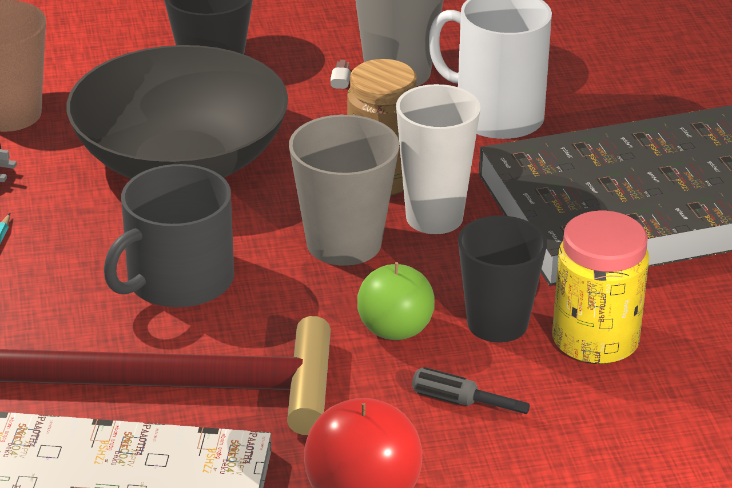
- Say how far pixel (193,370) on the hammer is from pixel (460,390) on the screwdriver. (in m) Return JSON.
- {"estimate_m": 0.2}
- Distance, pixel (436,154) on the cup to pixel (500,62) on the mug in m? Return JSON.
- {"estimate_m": 0.17}
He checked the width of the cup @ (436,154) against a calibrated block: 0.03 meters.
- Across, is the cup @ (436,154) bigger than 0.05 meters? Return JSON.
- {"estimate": false}
